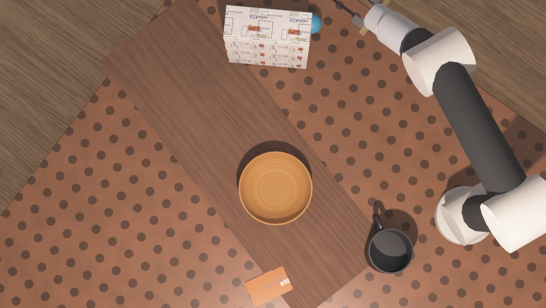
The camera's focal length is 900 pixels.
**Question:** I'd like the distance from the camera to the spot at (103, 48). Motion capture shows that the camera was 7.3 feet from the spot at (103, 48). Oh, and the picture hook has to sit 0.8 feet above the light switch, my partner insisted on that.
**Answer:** 7.3 feet

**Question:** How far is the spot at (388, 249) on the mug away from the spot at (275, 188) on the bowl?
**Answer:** 0.7 feet

